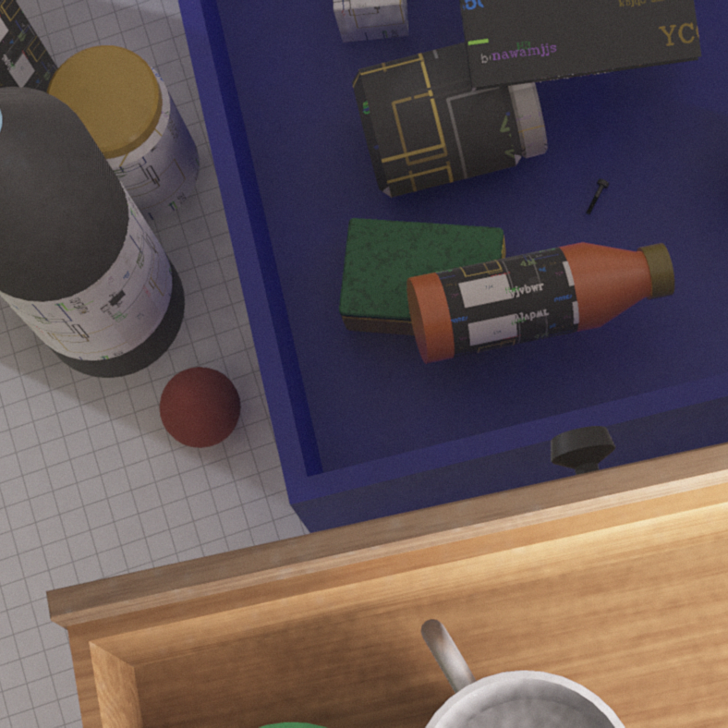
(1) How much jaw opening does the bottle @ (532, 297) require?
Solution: 4.7 cm
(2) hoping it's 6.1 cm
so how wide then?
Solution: 4.7 cm
